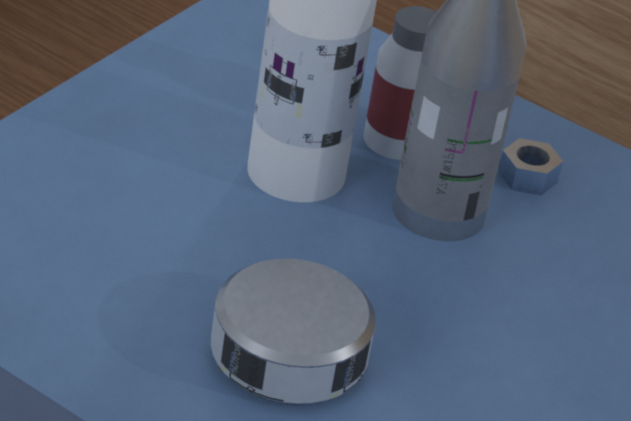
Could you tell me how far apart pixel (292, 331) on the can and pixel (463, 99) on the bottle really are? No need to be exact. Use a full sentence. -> The direct distance between pixel (292, 331) on the can and pixel (463, 99) on the bottle works out to 0.17 m.
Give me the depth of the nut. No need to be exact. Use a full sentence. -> Along the camera's viewing axis, the nut is 1.13 m out.
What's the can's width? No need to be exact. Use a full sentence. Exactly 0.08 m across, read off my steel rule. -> Edge to edge, the can spans 0.08 m.
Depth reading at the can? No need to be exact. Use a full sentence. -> The range from the camera to the can is 0.93 m.
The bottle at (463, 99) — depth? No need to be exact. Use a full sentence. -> Along the camera's viewing axis, the bottle at (463, 99) is 0.99 m out.
